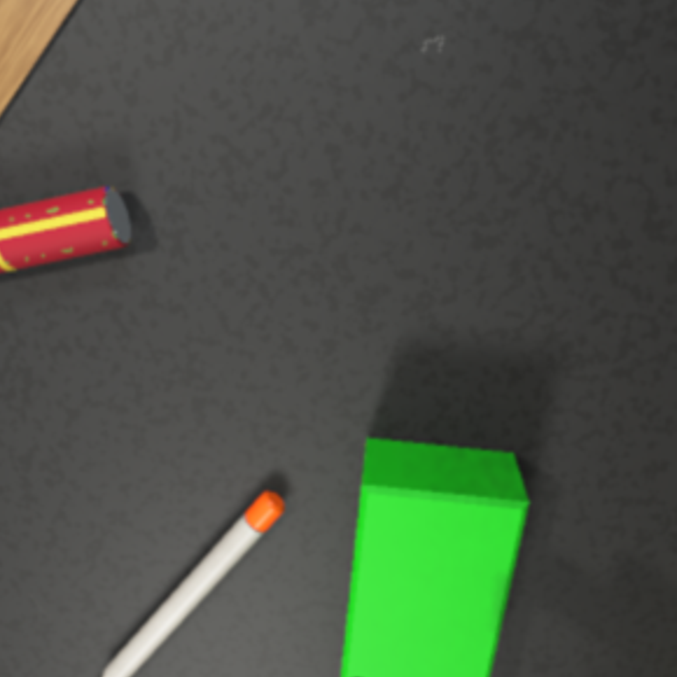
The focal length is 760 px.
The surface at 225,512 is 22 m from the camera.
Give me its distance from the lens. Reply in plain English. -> About 22.3 cm, going by the photo. Is 22 m a typo?
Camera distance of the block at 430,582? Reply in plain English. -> That's 19 cm.
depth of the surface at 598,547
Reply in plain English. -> 21.8 cm.
